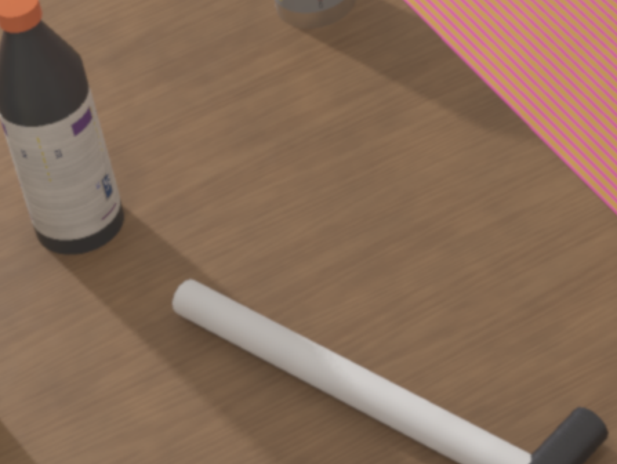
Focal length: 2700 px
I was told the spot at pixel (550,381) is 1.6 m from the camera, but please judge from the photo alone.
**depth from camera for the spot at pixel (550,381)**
1.72 m

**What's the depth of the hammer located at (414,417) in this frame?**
1.69 m

